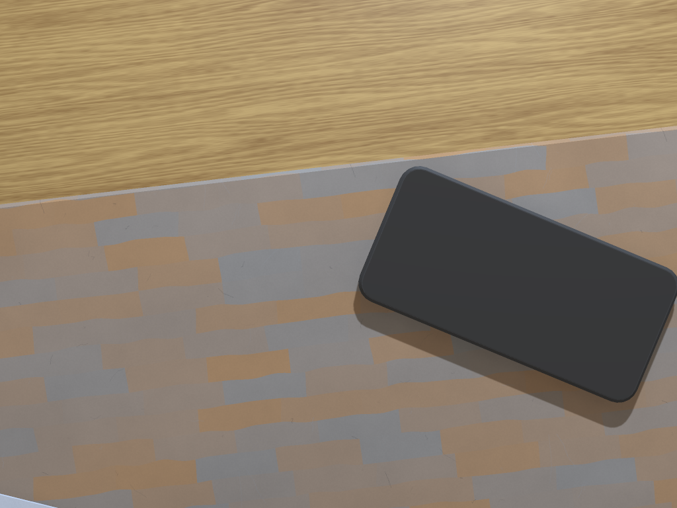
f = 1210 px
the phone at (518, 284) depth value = 62 cm
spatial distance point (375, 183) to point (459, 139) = 82.6 cm
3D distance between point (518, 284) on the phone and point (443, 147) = 83.1 cm
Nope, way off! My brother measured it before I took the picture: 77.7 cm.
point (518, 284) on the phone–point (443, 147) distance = 77.7 cm
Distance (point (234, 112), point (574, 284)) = 81.6 cm
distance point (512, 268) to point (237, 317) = 13.4 cm
